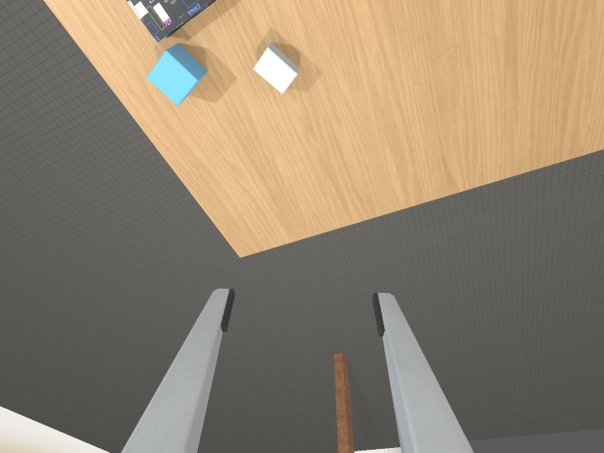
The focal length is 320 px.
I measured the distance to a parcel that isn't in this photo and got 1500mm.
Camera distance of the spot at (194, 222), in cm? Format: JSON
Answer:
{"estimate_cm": 171.4}
